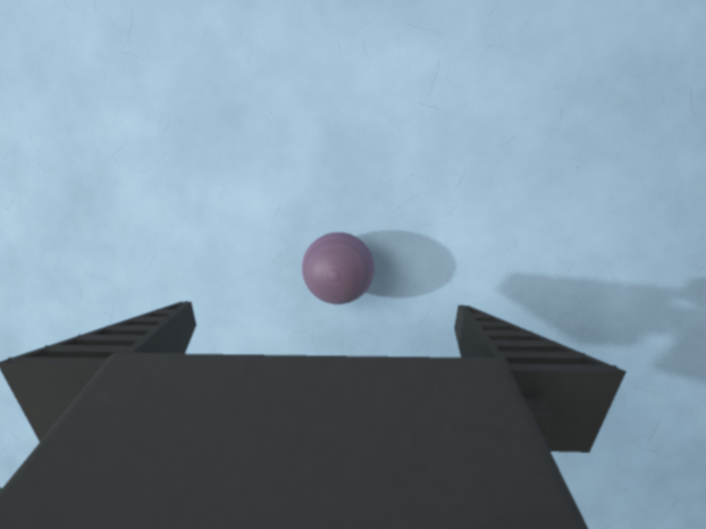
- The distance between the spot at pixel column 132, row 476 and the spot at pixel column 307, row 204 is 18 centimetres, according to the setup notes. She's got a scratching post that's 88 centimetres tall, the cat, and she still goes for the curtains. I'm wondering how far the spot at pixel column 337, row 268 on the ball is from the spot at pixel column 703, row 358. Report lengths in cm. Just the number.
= 21.9
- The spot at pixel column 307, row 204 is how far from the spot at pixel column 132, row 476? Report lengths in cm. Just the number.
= 18
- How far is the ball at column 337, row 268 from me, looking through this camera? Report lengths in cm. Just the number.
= 19.5
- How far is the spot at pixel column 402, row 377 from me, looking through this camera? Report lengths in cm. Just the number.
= 8.5
